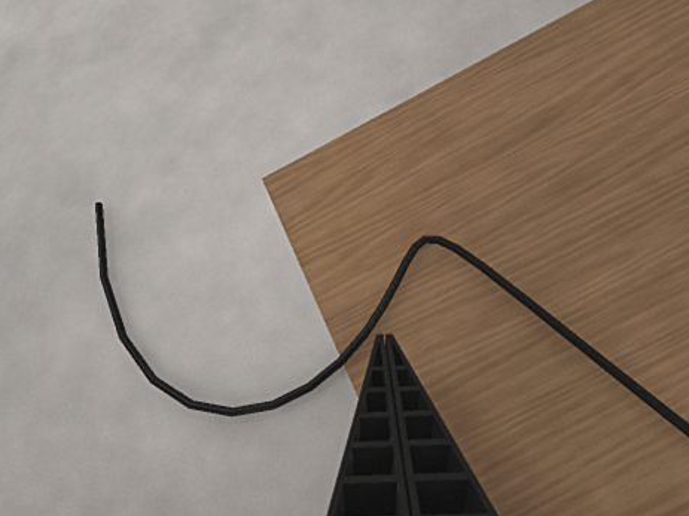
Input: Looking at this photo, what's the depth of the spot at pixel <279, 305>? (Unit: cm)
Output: 20.5
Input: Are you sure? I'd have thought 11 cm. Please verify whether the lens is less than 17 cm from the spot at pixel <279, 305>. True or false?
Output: false
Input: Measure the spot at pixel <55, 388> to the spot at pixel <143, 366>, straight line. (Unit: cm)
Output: 5.5
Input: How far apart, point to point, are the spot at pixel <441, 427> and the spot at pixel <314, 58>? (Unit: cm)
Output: 23.1
